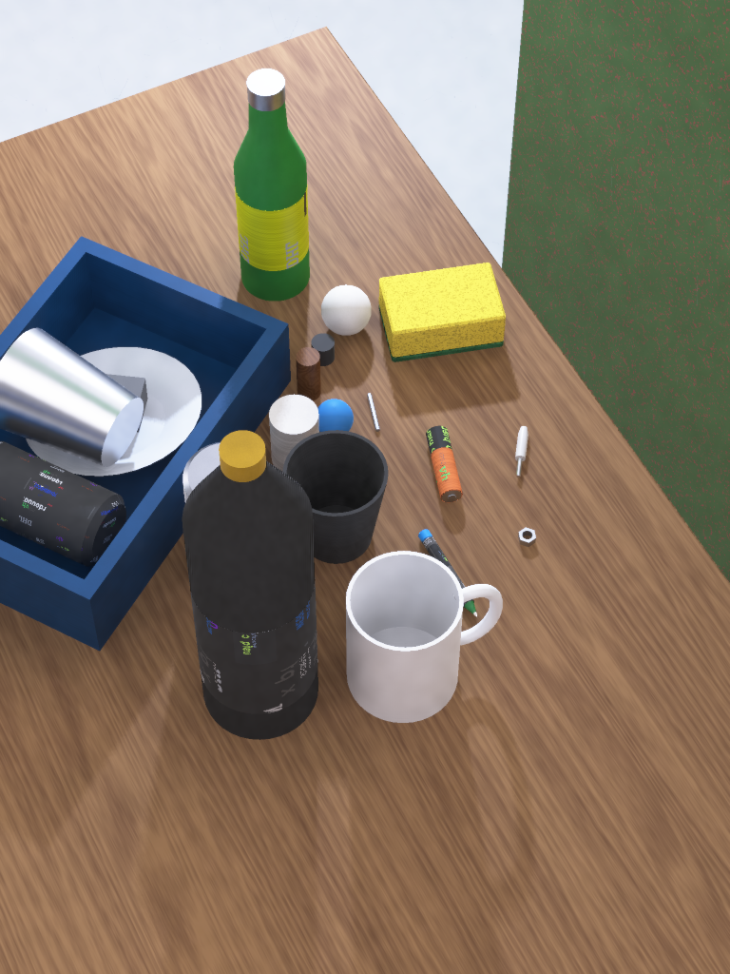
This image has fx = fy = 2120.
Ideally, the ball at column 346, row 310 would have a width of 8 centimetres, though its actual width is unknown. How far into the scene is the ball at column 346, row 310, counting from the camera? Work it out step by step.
True size ≈ 4.2 cm
Opposite edges: (321, 310), (371, 310)
Apparent size = 371 - 321 = 50 px
Depth = focal length · true size / apparent size = 2120 · 4.2 / 50 = 178.1 cm
